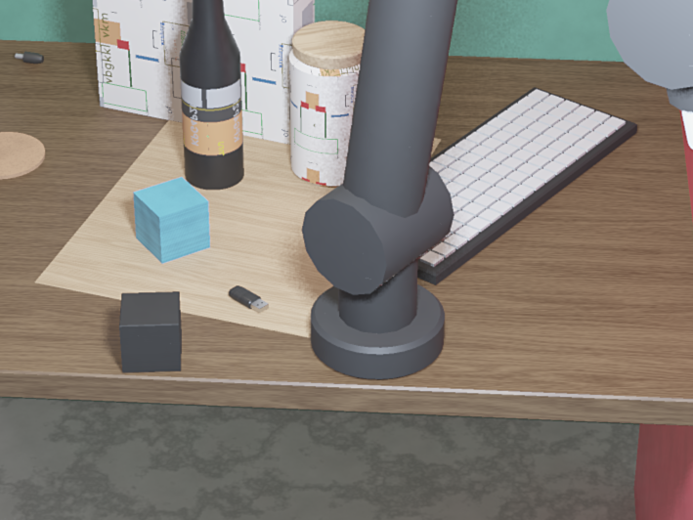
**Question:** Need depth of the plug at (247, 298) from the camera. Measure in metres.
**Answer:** 1.99 metres

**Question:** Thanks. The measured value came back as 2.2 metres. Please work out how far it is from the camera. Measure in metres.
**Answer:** 2.2 metres

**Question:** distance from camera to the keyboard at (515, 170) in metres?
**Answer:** 2.39 metres

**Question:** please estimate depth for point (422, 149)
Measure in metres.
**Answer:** 1.99 metres

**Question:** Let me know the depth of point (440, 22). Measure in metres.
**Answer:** 1.9 metres

